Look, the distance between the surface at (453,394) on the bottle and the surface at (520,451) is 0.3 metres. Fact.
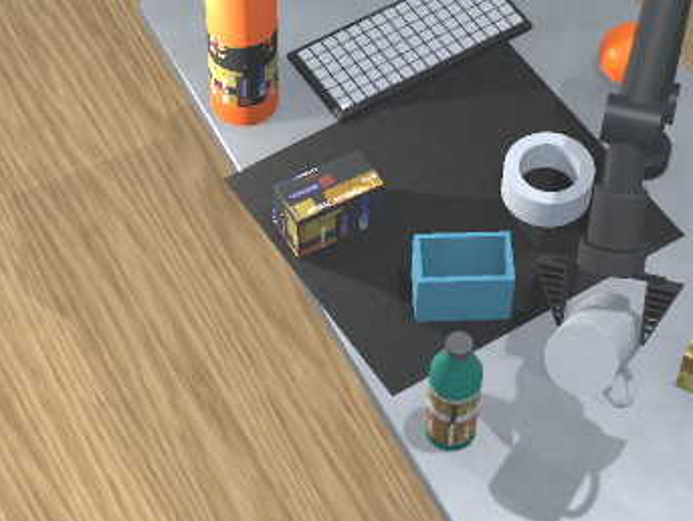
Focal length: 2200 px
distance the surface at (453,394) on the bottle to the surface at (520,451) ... 0.3 metres
